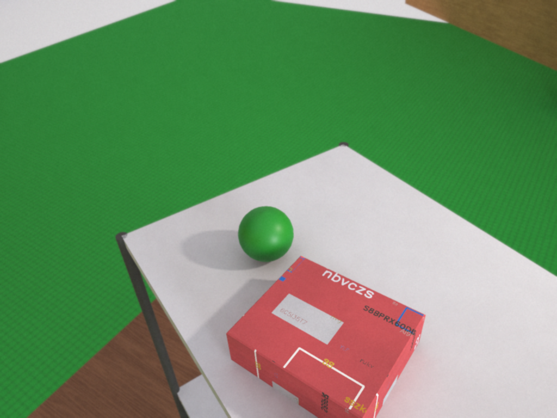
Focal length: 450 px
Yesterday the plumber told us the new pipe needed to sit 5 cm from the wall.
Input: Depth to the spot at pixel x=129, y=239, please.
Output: 36 cm
